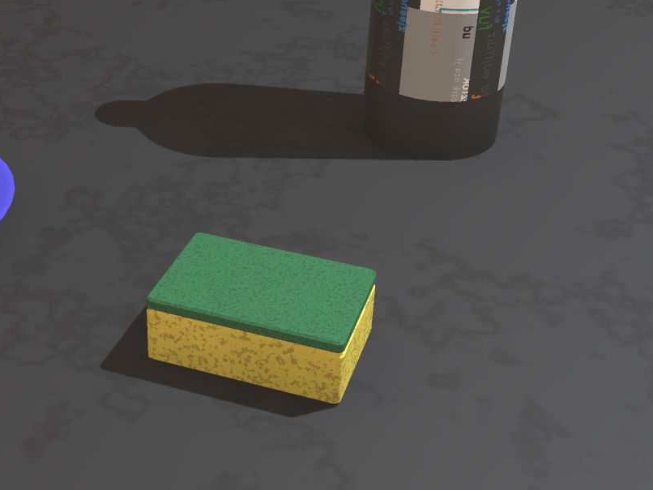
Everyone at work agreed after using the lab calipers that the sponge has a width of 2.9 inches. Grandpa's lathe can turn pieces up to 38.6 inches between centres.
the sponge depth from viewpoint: 20.4 inches
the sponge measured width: 2.9 inches
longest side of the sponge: 4.4 inches
